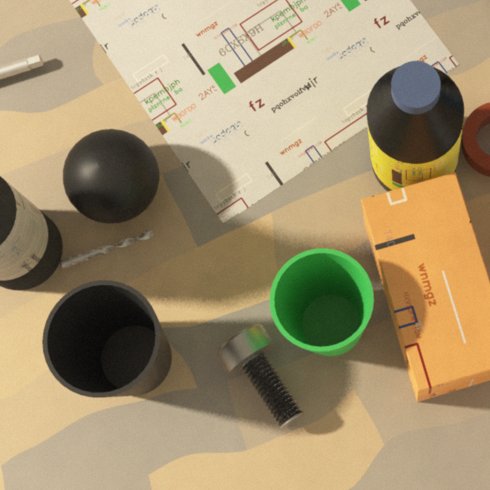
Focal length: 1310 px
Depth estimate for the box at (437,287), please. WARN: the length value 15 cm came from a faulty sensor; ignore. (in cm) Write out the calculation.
Physical span ≈ 14.0 cm
Endpoints: (408, 186), (467, 387)
Span in pixels = √((467 - 408)² + (387 - 186)²) = 209 px
Depth = focal length · physical span / span in pixels = 1310 · 14.0 / 209 = 87.8 cm
